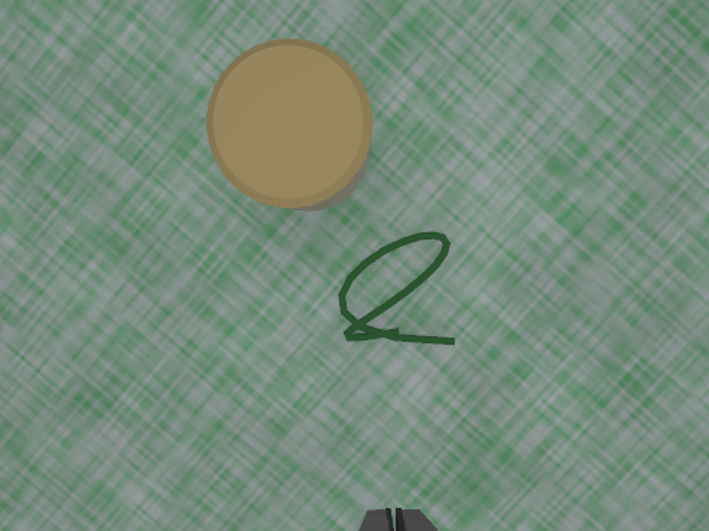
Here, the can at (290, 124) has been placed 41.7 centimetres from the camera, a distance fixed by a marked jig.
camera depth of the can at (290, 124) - 41.7 centimetres
